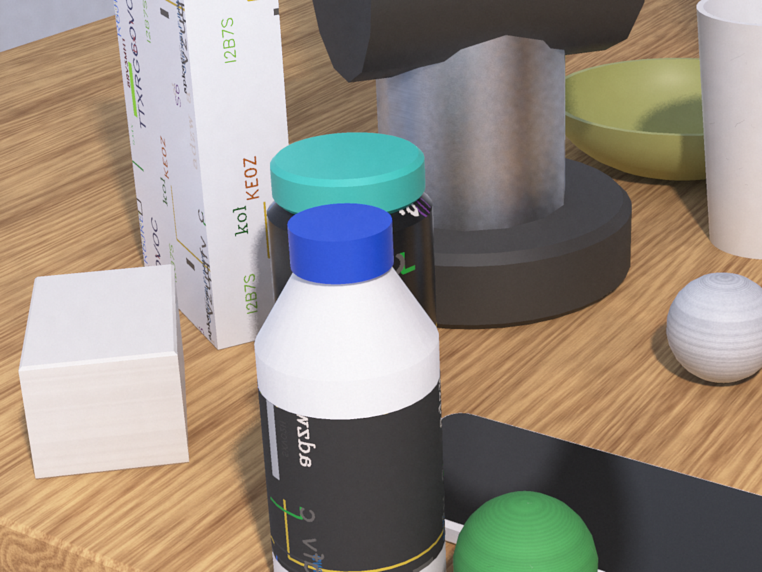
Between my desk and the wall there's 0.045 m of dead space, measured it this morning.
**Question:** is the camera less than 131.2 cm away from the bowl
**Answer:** yep

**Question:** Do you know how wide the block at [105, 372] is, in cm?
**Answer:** 5.7 cm

